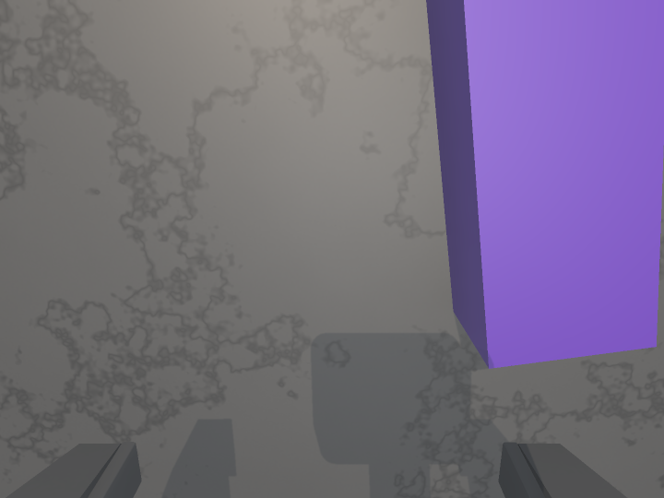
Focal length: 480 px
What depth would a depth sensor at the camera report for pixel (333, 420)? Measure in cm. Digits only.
15.6

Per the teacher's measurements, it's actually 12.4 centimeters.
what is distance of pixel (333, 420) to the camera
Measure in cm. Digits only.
12.4

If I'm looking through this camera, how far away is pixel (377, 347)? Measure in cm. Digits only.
11.8

